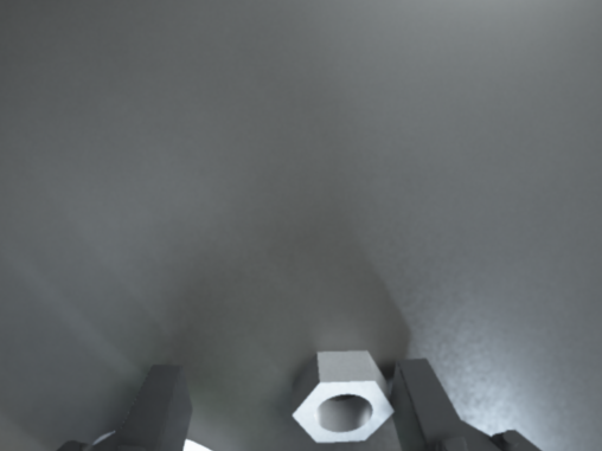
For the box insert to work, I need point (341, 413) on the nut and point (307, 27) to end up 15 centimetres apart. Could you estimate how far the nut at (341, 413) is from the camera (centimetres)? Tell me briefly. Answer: The distance from the camera to the nut at (341, 413) is 11.7 centimetres.
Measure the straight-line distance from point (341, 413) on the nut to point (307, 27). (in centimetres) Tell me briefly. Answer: Measured in 3D, the distance from point (341, 413) on the nut to point (307, 27) is 10.8 centimetres.
